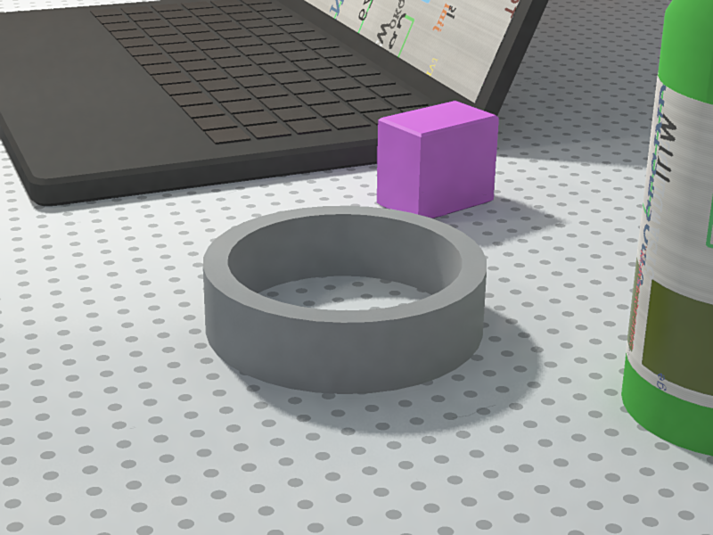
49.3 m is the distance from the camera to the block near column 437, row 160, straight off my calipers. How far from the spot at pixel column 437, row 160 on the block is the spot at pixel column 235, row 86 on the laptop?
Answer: Approx. 16.7 cm.
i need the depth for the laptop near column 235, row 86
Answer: Approx. 62.4 cm.
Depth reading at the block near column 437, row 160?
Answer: 49.3 m can't be right. It looks like about 49.3 cm.
